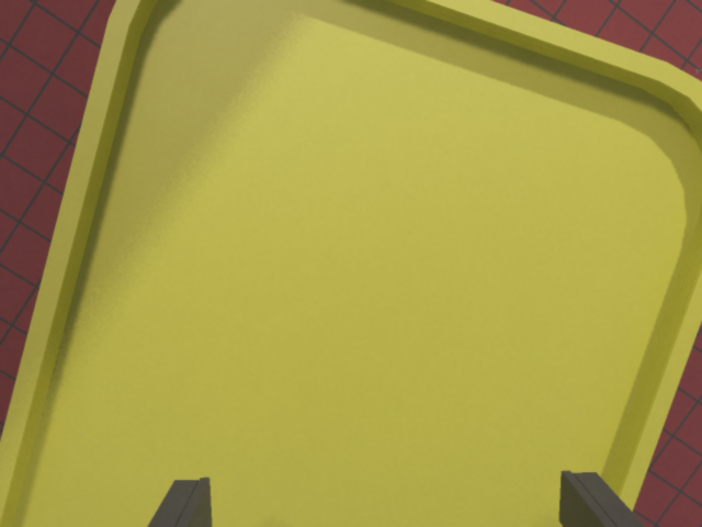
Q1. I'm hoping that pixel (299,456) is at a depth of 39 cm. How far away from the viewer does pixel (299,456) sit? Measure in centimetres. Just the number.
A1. 16.9

